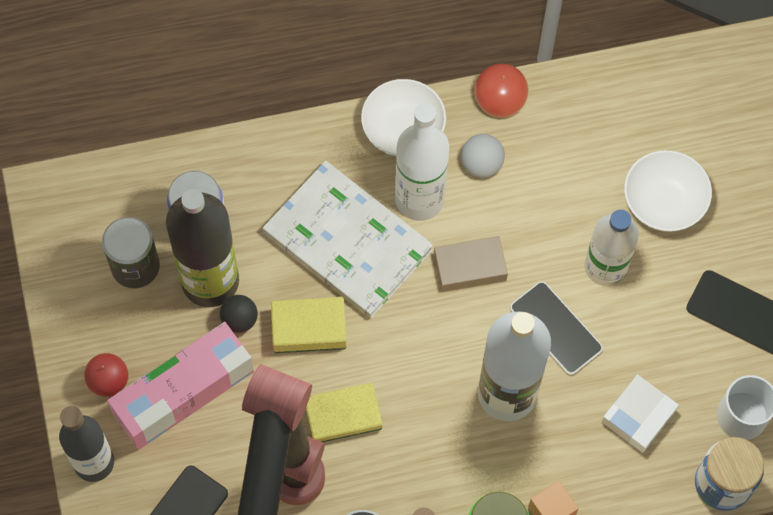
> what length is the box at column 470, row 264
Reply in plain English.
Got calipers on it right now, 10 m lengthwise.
That 10 m doesn't fit this picture. I'd estimate 10cm.
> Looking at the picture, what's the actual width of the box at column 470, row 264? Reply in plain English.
Just about 7cm.
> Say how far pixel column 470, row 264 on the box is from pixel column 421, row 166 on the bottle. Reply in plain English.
Roughly 20cm in a straight line.
